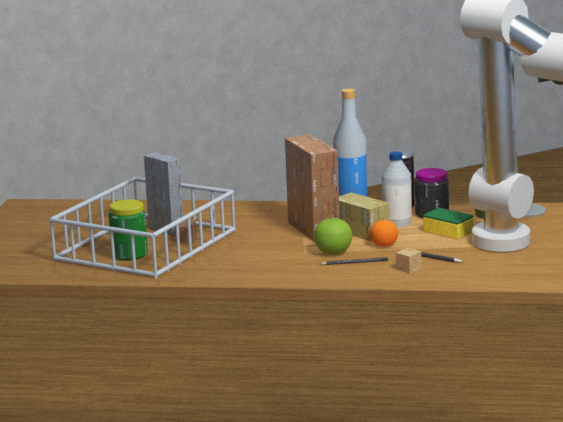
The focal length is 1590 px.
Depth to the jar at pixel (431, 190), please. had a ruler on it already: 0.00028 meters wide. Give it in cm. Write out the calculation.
0.00028 meters can't be right, so I'll go by the picture.
Real span ≈ 7.8 cm
Edges: (414, 193), (448, 193)
Apparent span = 448 - 414 = 34 px
Depth = focal length × real span / apparent span = 1590 × 7.8 / 34 = 364.8 cm
